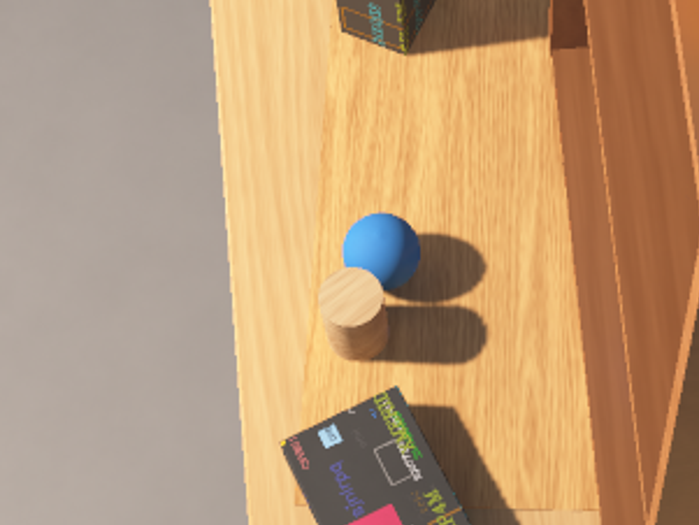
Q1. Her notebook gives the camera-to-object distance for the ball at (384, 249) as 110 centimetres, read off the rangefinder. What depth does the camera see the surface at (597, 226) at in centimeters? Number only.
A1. 113.3

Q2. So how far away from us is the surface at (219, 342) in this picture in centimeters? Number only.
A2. 201.2

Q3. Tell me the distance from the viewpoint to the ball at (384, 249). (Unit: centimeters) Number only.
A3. 110

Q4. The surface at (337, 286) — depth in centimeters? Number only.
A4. 108.4

